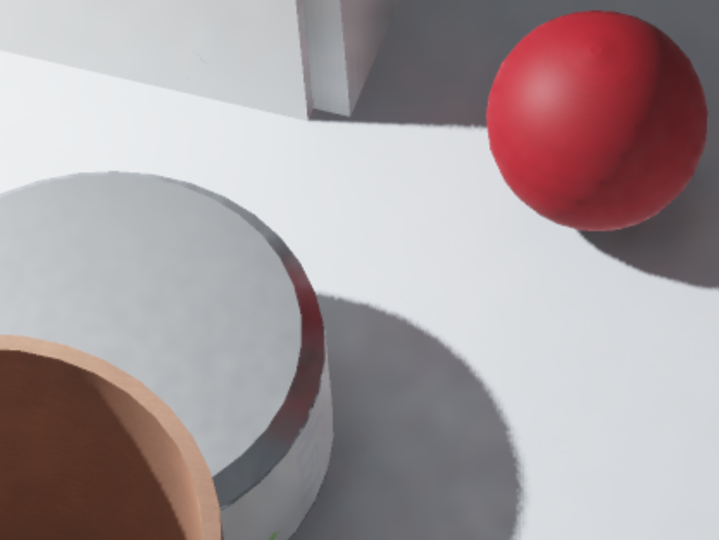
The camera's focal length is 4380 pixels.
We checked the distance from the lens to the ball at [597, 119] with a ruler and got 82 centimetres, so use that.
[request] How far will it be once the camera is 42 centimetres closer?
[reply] 40 centimetres
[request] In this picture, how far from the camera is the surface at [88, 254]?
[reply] 81.2 centimetres
